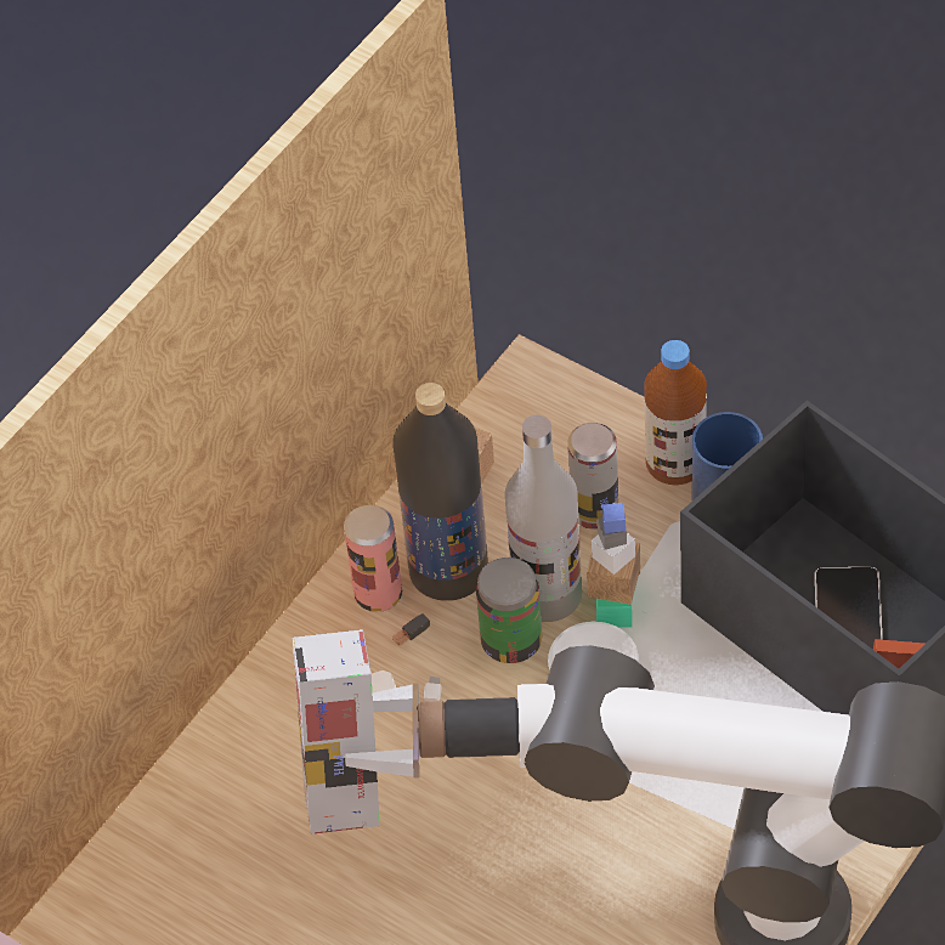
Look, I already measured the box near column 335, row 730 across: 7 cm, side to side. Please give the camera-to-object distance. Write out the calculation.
Real span ≈ 7.0 cm (from the question)
Edges: (301, 734), (373, 729)
Apparent span = √((373 − 301)² + (734 − 729)²) = 72 px
Focal length ≈ 3160 px
Distance from the camera = focal length × real span ÷ apparent span = 3160 × 7.0 ÷ 72 = 307.2 cm
